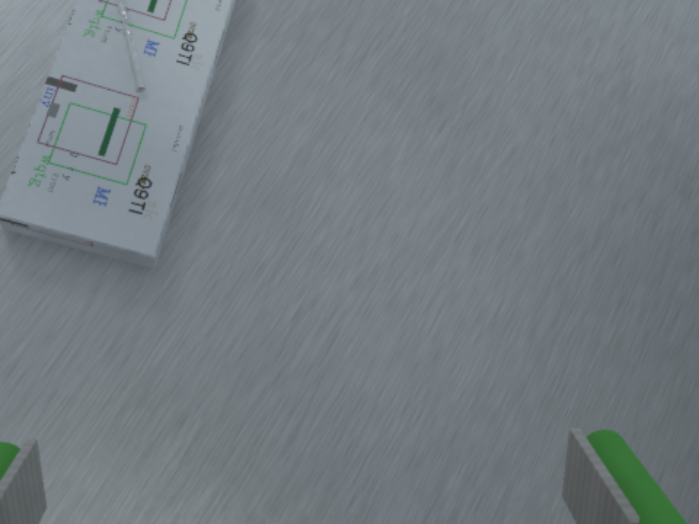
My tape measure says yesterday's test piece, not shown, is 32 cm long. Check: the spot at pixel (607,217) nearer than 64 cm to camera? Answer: Yes.
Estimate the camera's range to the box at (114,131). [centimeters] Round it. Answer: 35
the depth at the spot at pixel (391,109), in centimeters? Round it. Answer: 41
